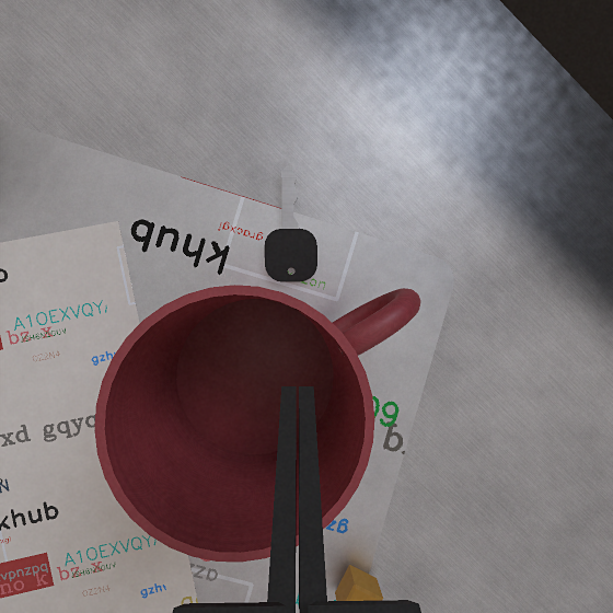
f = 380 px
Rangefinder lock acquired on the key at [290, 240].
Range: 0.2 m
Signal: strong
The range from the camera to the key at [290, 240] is 0.2 m.
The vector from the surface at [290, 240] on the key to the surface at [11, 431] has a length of 0.173 m.
